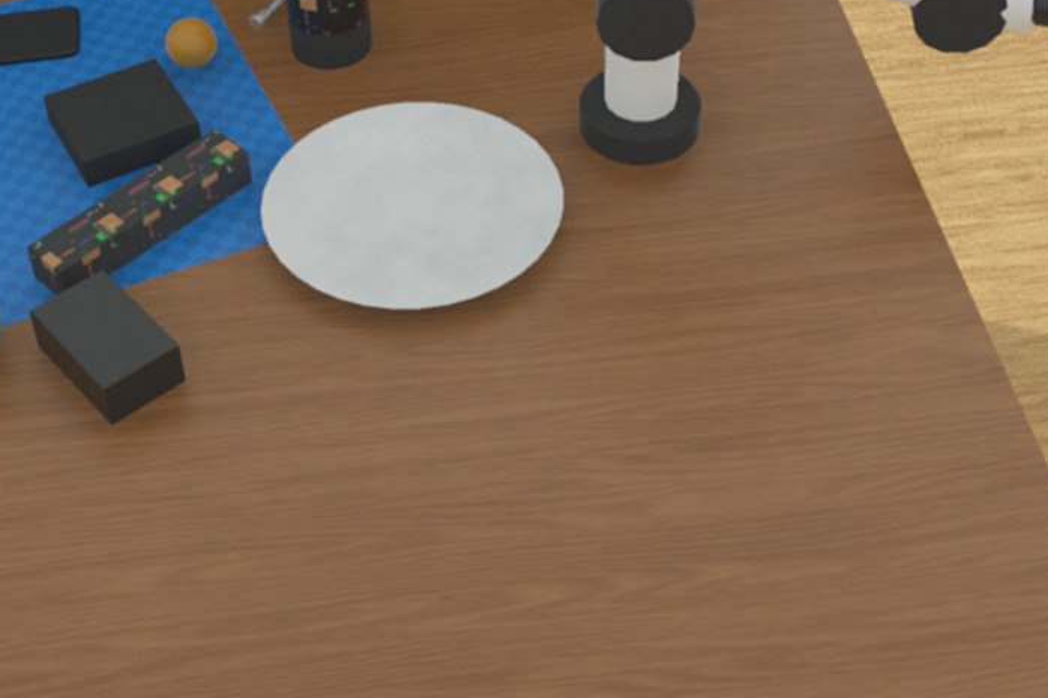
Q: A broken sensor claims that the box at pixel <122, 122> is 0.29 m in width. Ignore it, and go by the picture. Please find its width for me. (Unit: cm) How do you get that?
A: Distance ≈ 161.0 cm
Edge pixels: (61, 143), (183, 99)
Size in the image = √((183 − 61)² + (143 − 99)²) = 130 px
Focal length ≈ 1850 px
Real size = distance × size in the image ÷ focal length = 161.0 × 130 ÷ 1850 = 11.3 cm
